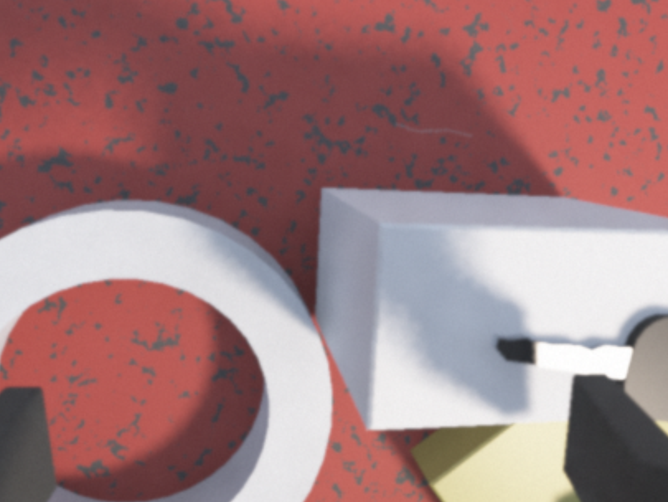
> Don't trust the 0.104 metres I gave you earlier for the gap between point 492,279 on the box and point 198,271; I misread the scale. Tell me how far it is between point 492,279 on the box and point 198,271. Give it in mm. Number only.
79
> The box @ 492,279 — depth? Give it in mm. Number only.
123
